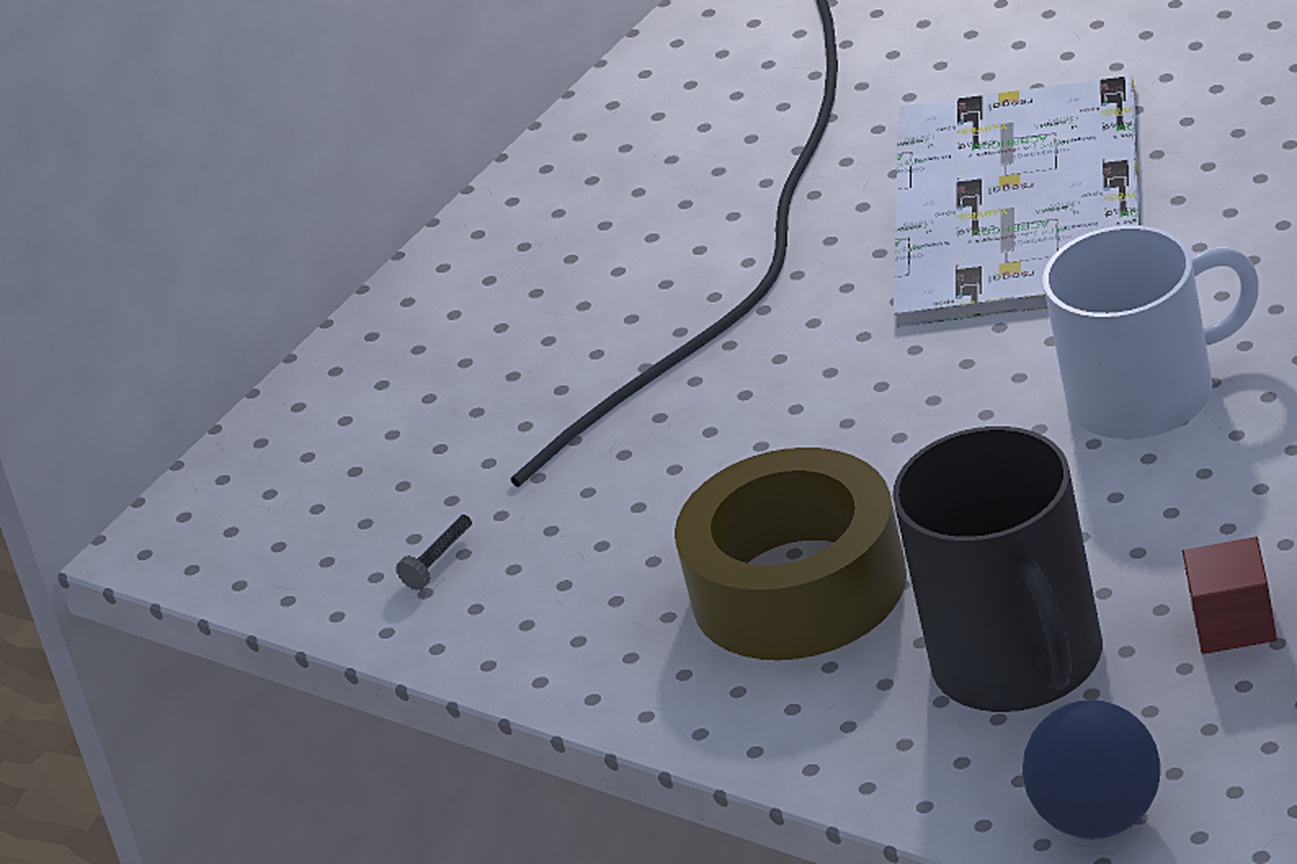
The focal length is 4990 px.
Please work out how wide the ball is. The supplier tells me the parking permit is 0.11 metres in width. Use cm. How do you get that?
Distance ≈ 239.0 cm
Edge pixels: (1042, 721), (1140, 818)
Span in the image = √((1140 - 1042)² + (818 - 721)²) = 138 px
Real span = distance · span in the image / focal length = 239.0 · 138 / 4990 = 6.6 cm
